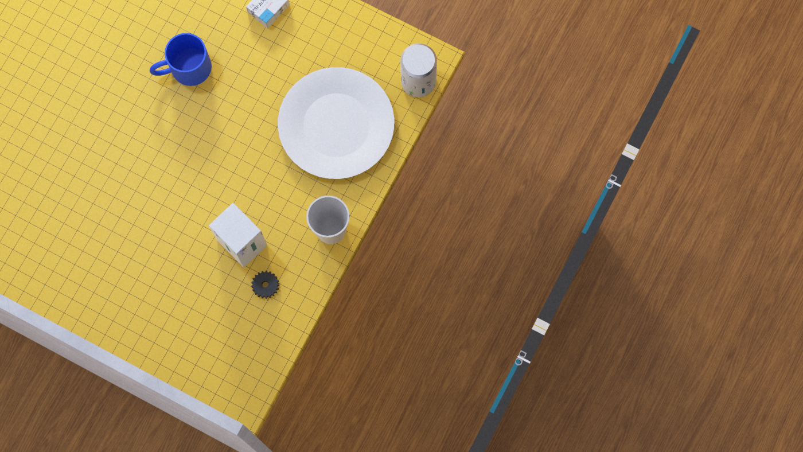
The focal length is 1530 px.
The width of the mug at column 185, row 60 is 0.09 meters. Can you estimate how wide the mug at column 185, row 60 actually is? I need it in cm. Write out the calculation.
Physical span ≈ 9.0 cm (given)
So the width is 9.0 cm.
